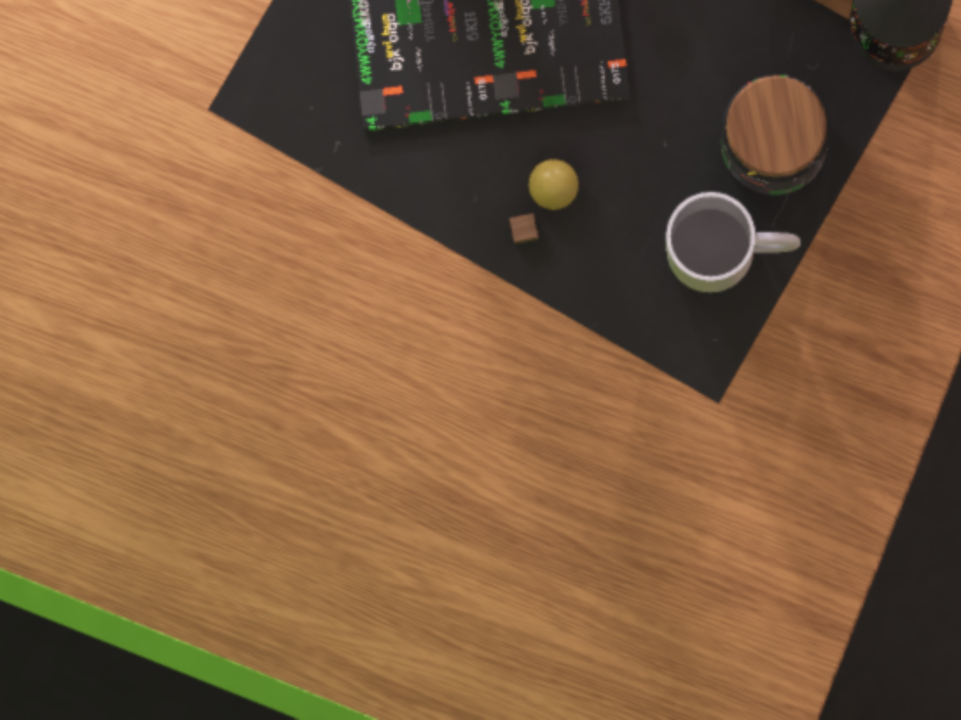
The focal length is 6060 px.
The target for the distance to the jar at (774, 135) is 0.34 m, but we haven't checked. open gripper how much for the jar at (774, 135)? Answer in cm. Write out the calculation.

Distance from the camera ≈ 476.6 cm
Edges: (722, 135), (829, 135)
Span in the image = 829 - 722 = 107 px
True span = distance from the camera · span in the image / focal length = 476.6 · 107 / 6060 = 8.4 cm
